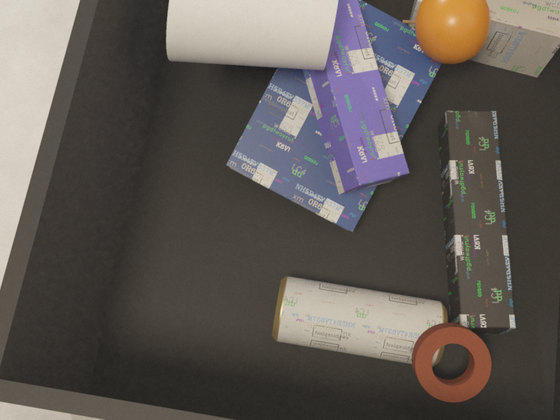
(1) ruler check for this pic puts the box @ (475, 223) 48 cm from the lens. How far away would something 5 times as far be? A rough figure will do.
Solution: 240 cm
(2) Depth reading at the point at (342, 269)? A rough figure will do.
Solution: 50 cm
